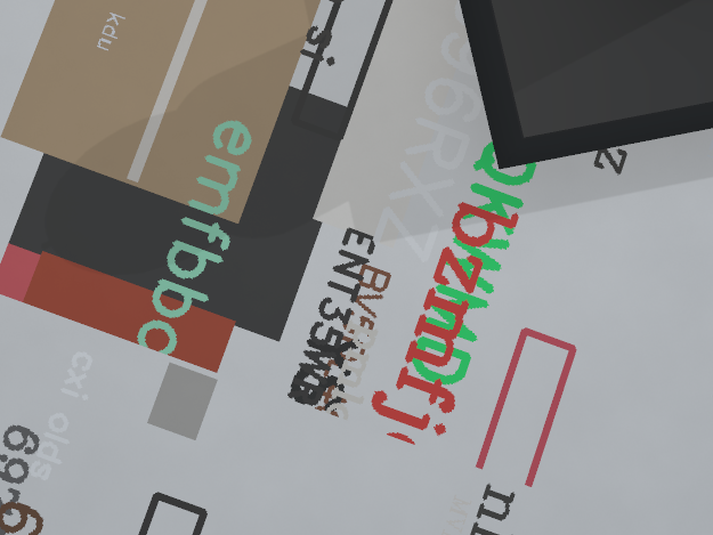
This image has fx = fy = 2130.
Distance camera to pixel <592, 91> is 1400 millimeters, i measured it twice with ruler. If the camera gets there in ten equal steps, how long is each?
140 millimeters.
